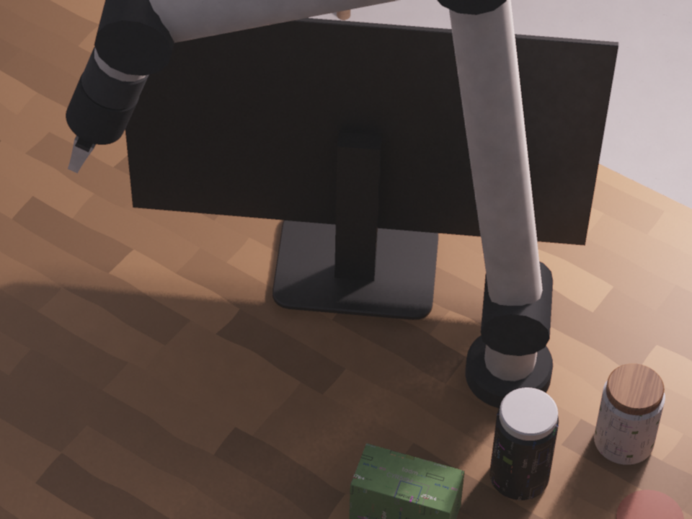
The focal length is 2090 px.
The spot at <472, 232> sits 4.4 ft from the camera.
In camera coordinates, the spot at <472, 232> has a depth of 4.4 ft.
